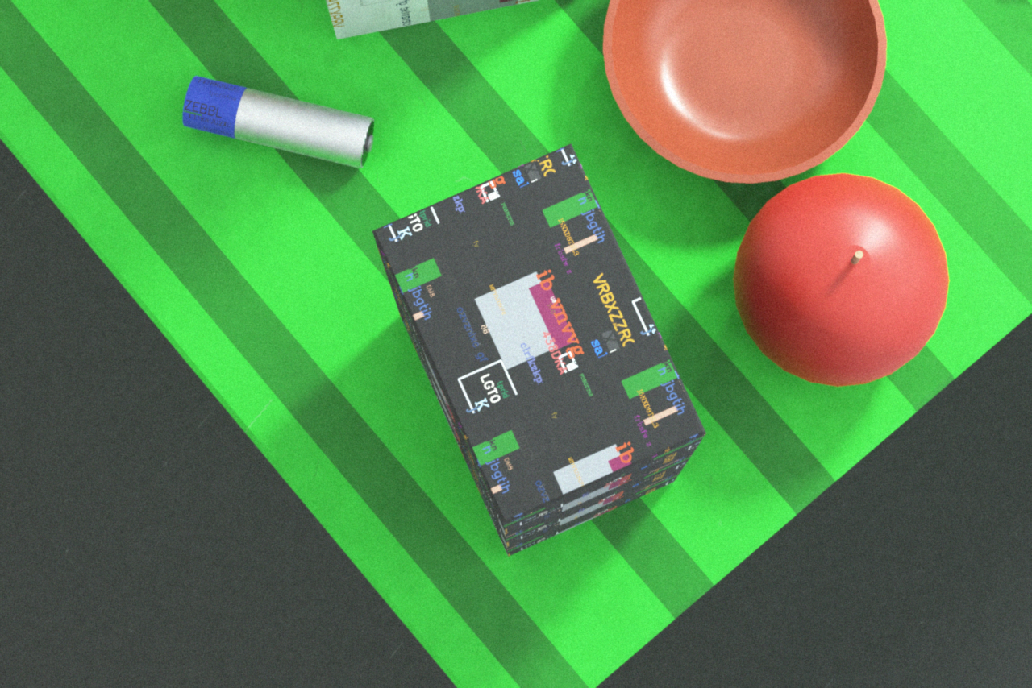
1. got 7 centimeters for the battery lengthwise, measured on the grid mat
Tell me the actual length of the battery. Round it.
7 centimeters
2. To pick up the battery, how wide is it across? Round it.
2 centimeters
